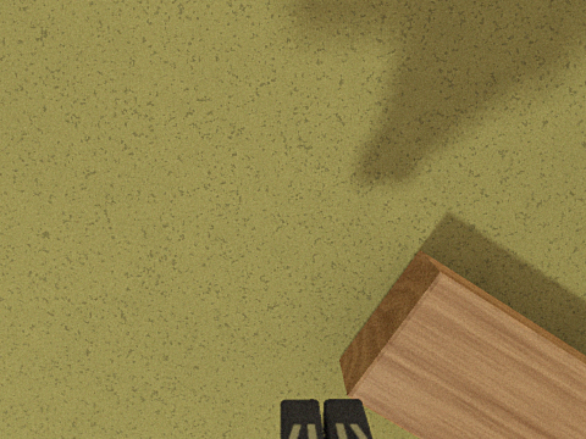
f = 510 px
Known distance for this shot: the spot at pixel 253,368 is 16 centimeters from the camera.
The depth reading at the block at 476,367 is 13.8 centimeters.
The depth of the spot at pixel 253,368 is 16 centimeters.
